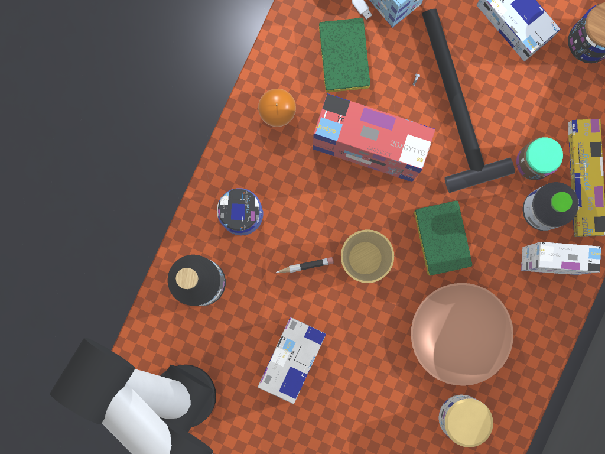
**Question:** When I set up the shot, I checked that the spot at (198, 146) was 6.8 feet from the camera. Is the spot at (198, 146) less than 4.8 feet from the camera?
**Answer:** No

